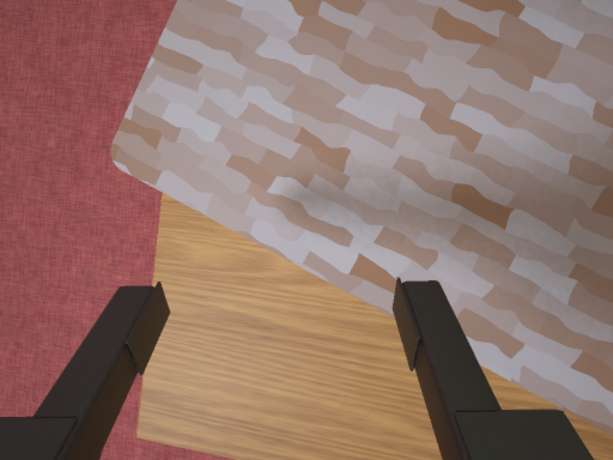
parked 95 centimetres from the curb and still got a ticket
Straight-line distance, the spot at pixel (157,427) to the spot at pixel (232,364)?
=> 5.6 centimetres
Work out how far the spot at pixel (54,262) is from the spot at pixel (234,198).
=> 100 centimetres
